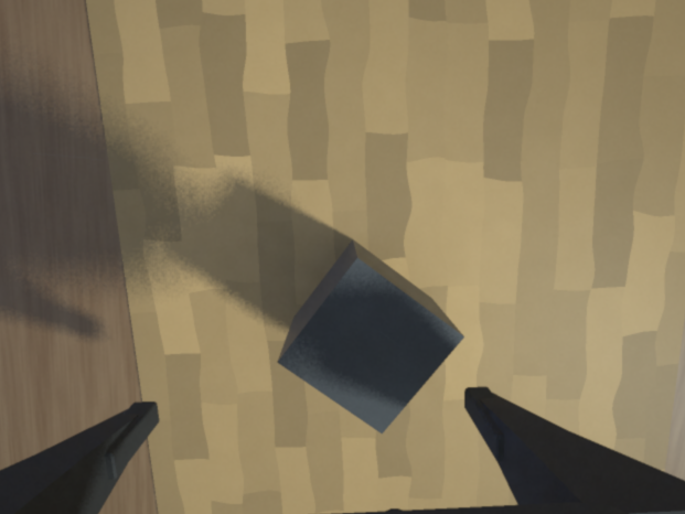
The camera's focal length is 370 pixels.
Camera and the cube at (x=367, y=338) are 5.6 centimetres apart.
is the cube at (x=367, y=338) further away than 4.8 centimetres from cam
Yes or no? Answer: yes
